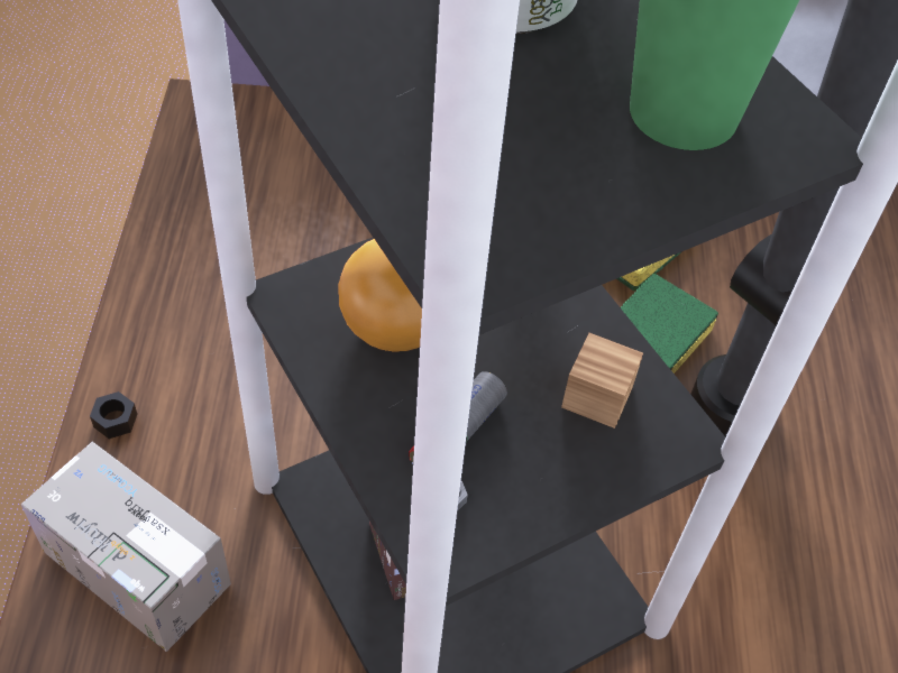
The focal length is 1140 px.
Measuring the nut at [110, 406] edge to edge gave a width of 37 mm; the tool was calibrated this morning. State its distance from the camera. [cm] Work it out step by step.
Physical size ≈ 3.7 cm (from the question)
Endpoints: (91, 421), (135, 409)
Apparent size = √((135 - 91)² + (421 - 409)²) = 46 px
Distance = focal length · physical size / apparent size = 1140 · 3.7 / 46 = 91.7 cm
